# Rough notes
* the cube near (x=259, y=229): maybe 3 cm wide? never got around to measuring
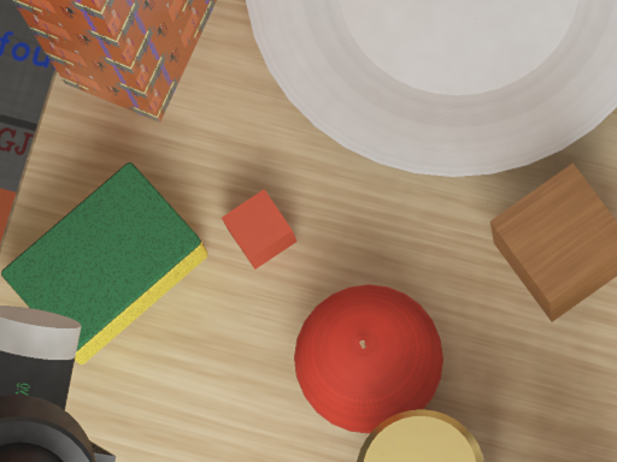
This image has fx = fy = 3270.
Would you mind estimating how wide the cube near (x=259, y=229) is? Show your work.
Depth: about 178.1 cm
Edges: (237, 244), (281, 214)
Size in the image = sqrt((281 - 237)^2 + (244 - 214)^2) = 53 px
Physical size = depth * size in the image / focal length = 178.1 * 53 / 3270 = 2.9 cm
